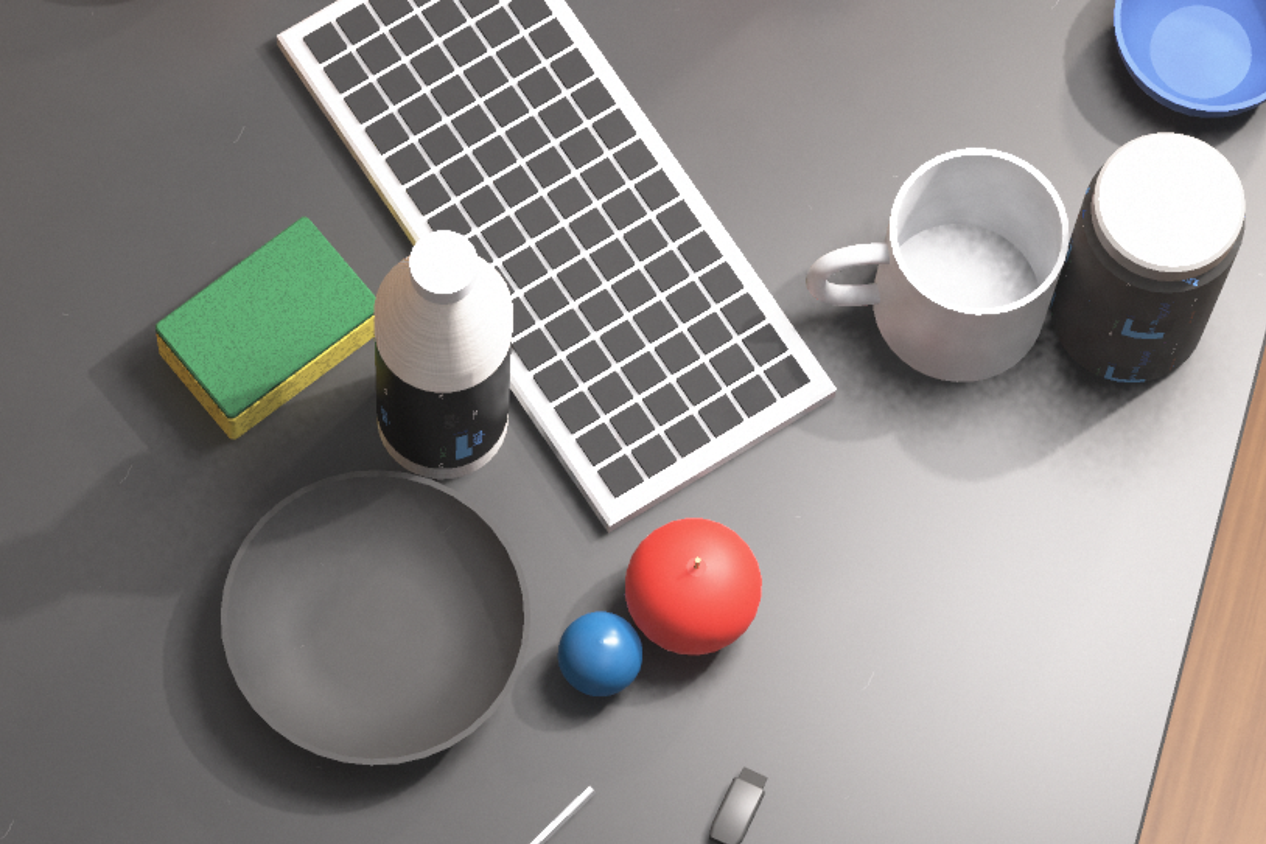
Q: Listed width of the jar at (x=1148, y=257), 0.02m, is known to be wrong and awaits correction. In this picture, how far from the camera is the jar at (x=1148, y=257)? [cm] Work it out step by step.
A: Real size ≈ 7.3 cm
Edge pixels: (1074, 226), (1222, 289)
Apparent size = √((1222 − 1074)² + (289 − 226)²) = 161 px
Focal length ≈ 4740 px
Distance from the camera = focal length × real size / apparent size = 4740 × 7.3 / 161 = 214.9 cm
